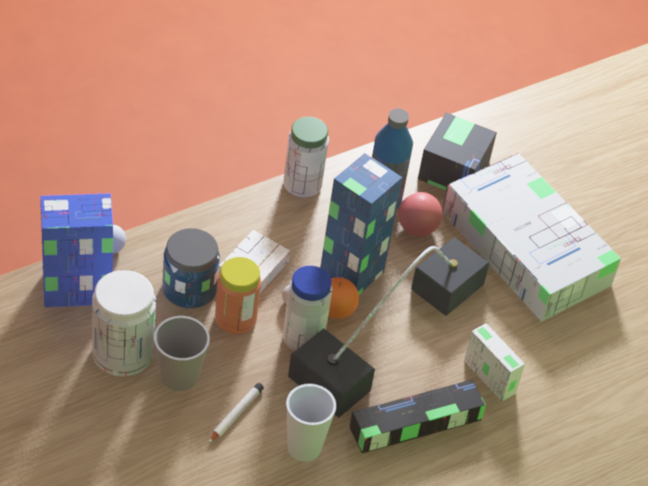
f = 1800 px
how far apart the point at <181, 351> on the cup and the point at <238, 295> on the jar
~0.4 ft
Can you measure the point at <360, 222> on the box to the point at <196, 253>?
~0.8 ft
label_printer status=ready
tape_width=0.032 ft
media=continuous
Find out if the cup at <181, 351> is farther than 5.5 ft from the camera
Yes
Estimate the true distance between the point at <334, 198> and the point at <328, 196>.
~0.8 ft
